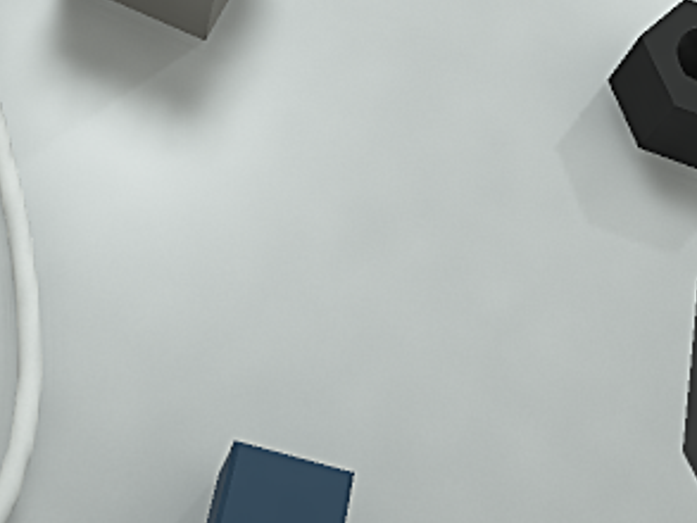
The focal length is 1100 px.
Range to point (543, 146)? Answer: 11.2 inches
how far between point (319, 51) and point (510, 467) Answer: 4.5 inches
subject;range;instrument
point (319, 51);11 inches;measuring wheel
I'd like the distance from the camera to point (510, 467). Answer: 9.5 inches
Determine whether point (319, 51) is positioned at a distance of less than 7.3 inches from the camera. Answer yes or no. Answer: no
